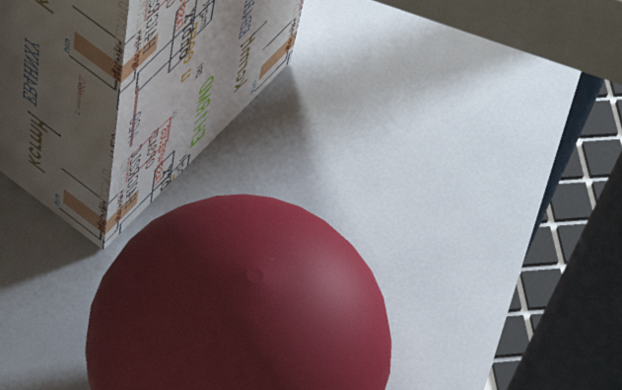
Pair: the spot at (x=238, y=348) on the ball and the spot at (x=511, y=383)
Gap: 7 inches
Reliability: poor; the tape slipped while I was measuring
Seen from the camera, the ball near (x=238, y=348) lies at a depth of 18 inches.
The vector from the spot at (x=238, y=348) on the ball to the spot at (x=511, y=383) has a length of 6 inches.
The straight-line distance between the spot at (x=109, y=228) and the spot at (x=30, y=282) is 1 inch.
